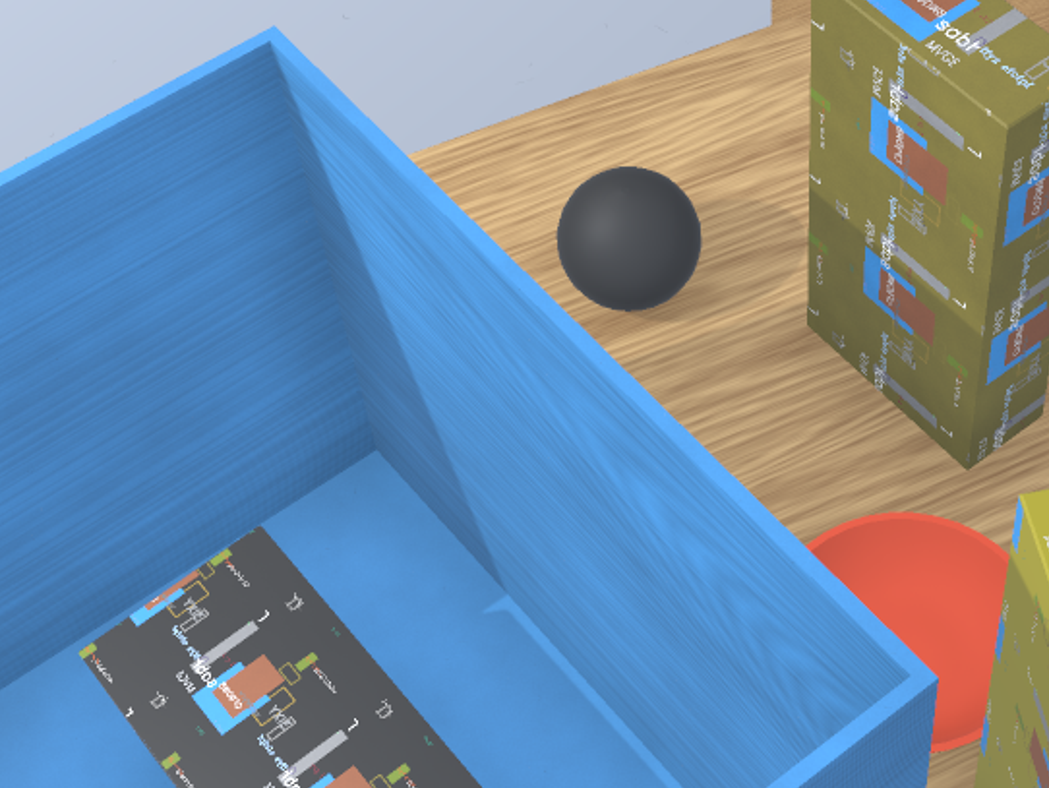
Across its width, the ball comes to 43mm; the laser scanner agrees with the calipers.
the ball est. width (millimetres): 43
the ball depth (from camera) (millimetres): 651
